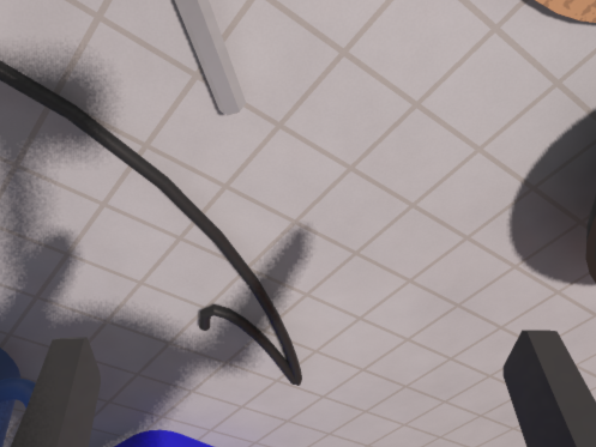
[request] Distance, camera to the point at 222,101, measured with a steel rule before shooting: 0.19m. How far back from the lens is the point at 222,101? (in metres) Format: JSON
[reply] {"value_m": 0.19}
